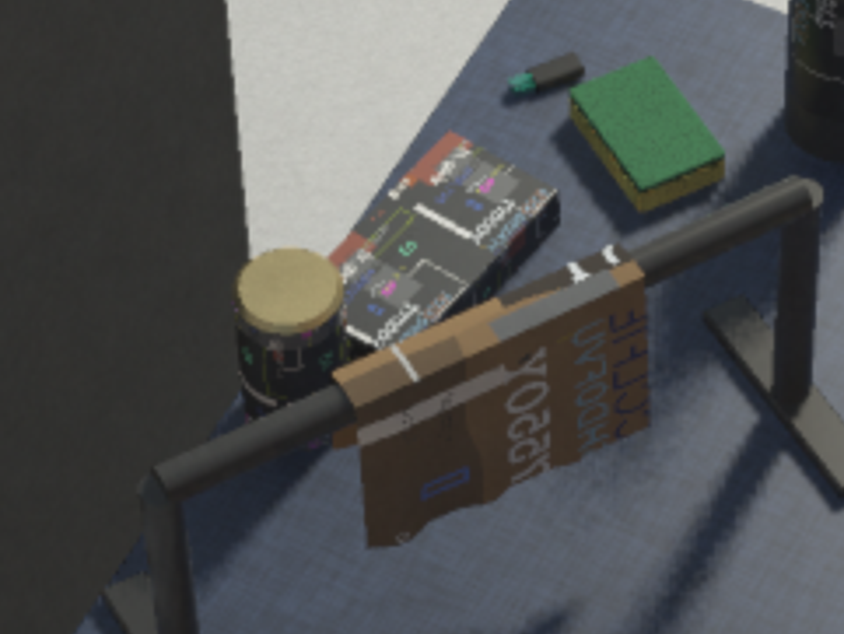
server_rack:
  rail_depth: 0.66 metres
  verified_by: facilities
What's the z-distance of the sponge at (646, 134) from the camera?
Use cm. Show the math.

Physical size ~ 6.8 cm
Endpoints: (604, 164), (687, 105)
Size in the image = sqrt((687 - 604)**2 + (164 - 105)**2) = 102 px
Focal length ~ 4420 px
Distance from the camera = focal length * physical size / size in the image = 4420 * 6.8 / 102 = 294.7 cm
